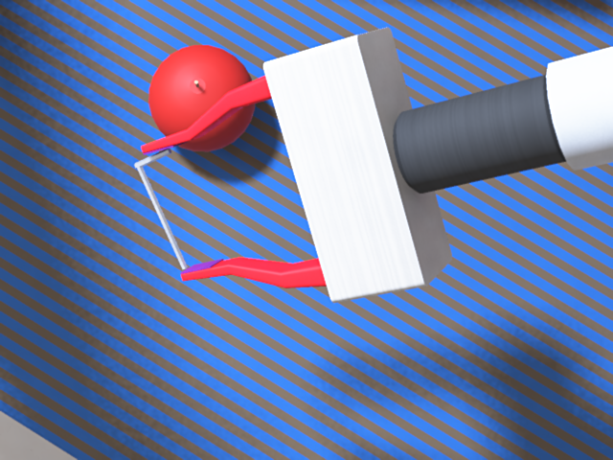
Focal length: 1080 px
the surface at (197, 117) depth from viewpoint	74.9 centimeters
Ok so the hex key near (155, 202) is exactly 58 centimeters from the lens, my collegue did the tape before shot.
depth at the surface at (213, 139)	76.3 centimeters
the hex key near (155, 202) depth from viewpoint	58 centimeters
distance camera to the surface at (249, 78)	77.4 centimeters
